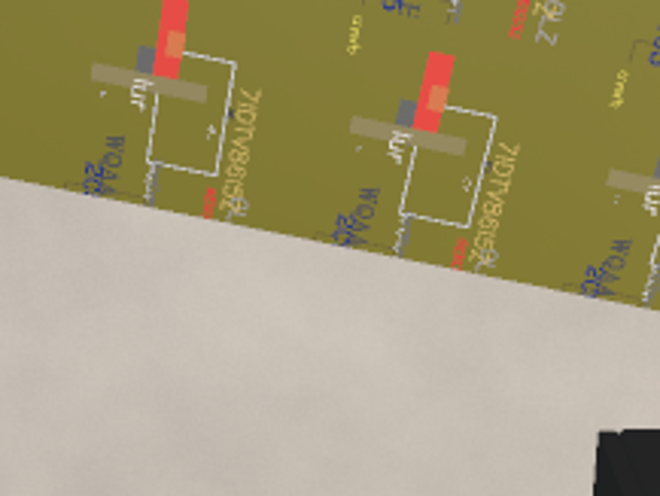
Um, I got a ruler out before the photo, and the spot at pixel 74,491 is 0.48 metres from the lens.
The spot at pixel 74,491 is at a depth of 0.48 metres.
